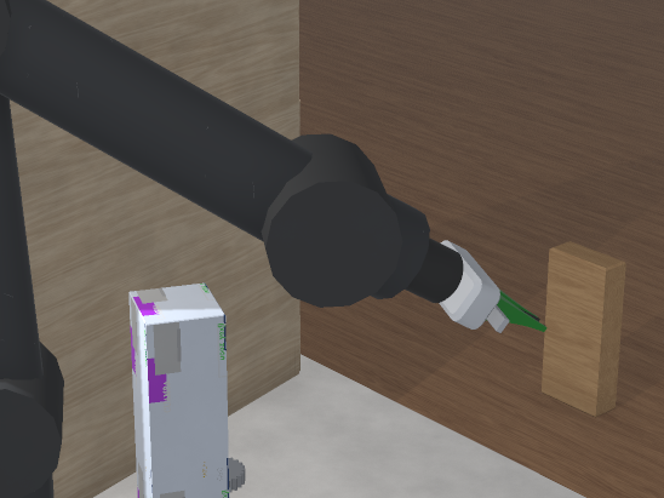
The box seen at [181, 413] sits 144 centimetres from the camera.
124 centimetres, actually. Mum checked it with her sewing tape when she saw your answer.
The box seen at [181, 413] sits 124 centimetres from the camera.
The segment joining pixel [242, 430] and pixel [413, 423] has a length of 14 centimetres.
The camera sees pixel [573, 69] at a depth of 476 centimetres.
